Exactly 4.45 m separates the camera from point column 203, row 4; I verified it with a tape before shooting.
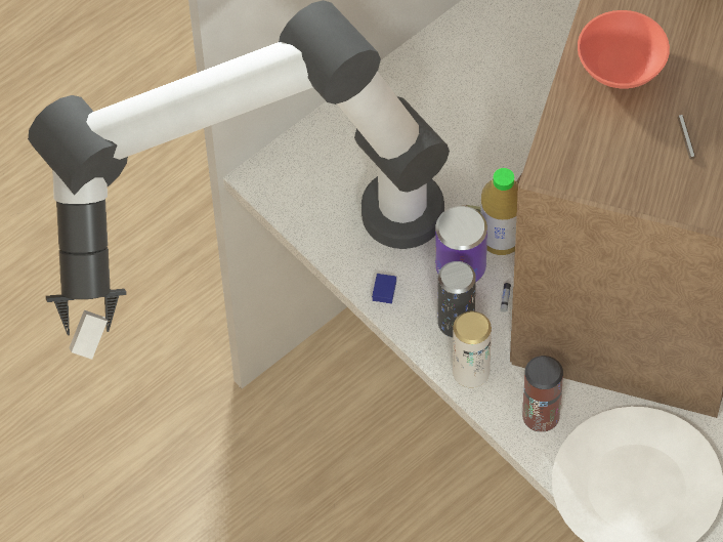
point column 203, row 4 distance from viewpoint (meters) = 4.45
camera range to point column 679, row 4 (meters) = 4.39
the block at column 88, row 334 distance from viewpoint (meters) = 4.42
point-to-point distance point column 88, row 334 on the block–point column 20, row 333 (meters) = 1.16
